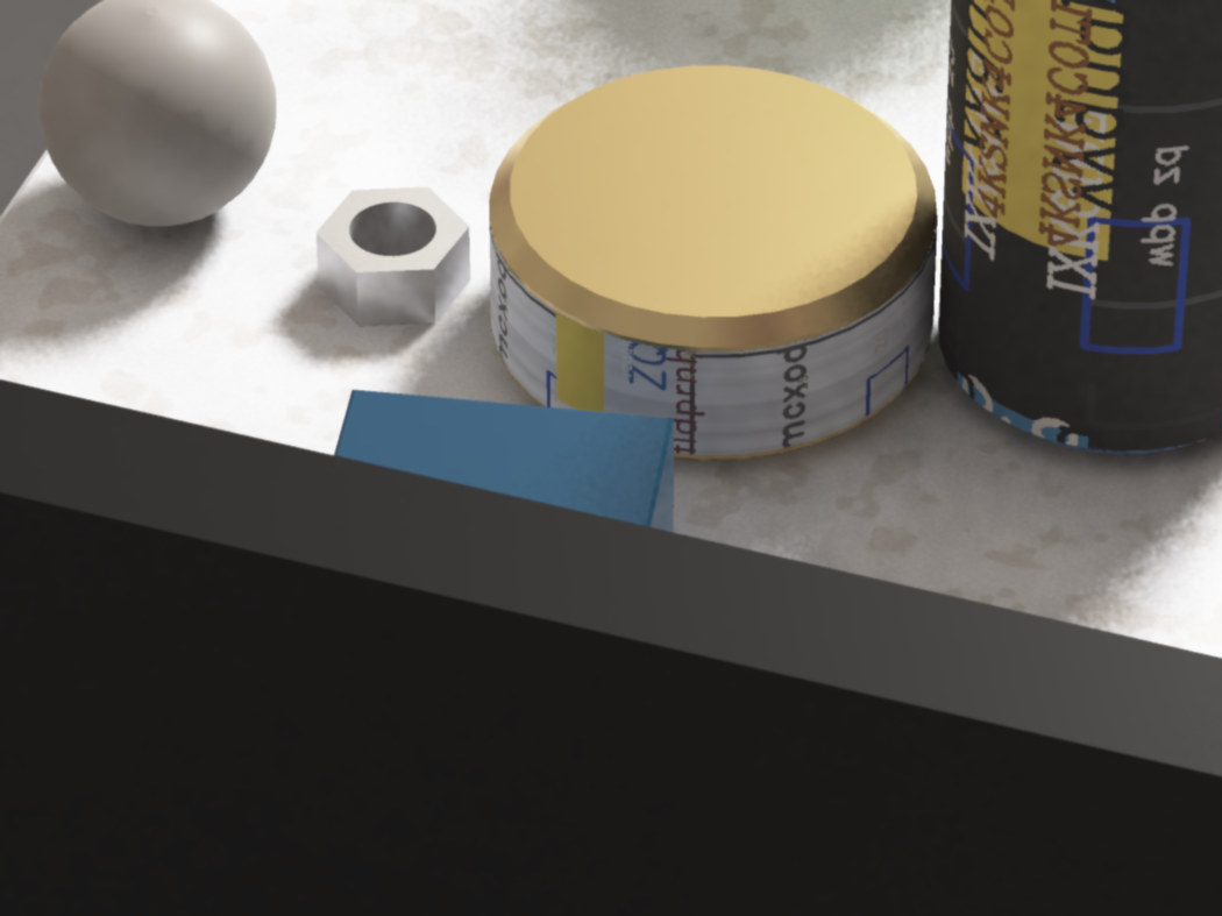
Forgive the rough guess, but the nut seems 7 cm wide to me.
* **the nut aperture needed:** 2.9 cm
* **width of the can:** 8.4 cm
